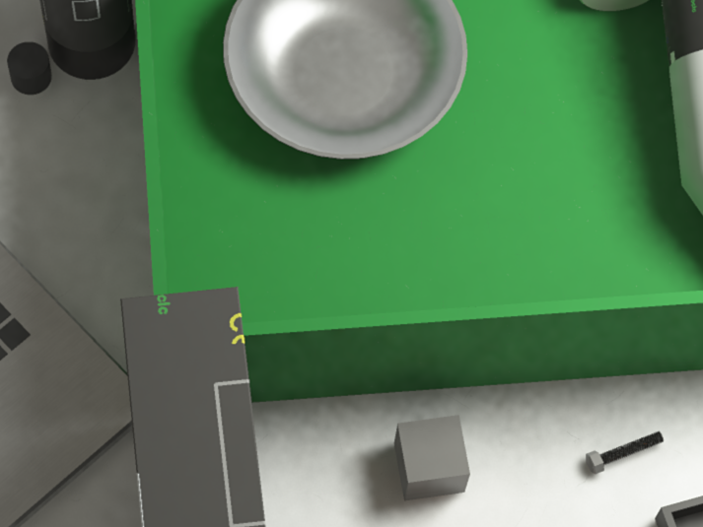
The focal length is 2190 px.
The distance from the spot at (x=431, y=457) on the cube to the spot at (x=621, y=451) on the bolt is 12.6 centimetres.
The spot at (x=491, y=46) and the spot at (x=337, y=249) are 18.5 centimetres apart.
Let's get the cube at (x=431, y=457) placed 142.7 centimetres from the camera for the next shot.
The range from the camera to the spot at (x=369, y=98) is 146.8 centimetres.
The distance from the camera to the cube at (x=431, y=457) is 134 centimetres.
